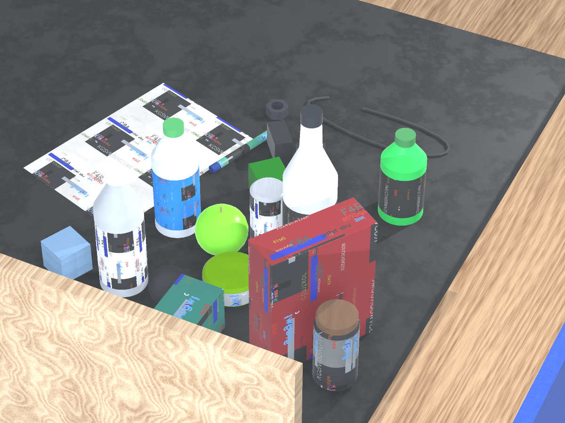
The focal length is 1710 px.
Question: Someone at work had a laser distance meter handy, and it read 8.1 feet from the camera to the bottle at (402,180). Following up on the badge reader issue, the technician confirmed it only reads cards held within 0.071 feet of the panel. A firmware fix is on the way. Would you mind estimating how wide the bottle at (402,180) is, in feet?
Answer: Approximately 0.2 feet.

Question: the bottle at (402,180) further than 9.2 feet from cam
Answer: No.

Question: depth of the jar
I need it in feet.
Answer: Approximately 7.3 feet.

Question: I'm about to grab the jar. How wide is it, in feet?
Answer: Approximately 0.2 feet.

